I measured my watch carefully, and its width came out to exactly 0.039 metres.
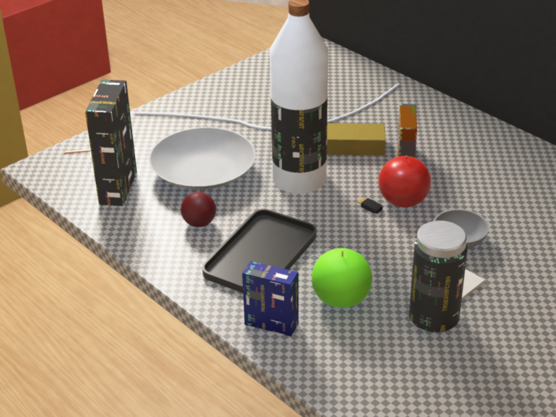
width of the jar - 0.07 metres
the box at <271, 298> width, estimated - 0.07 metres
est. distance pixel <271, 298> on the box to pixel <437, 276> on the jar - 0.22 metres
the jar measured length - 0.15 metres
